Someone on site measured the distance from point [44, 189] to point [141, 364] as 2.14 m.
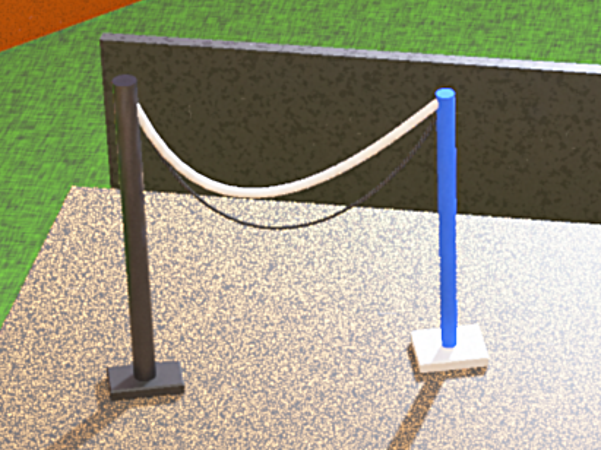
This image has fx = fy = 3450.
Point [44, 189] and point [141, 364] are 2.14 m apart.
